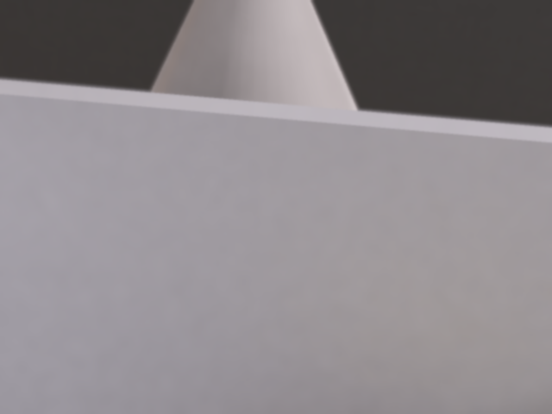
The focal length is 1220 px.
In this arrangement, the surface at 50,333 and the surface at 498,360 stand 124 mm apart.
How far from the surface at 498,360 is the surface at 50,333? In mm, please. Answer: 124
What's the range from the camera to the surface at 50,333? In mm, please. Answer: 341
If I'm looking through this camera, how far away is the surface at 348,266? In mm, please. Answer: 314
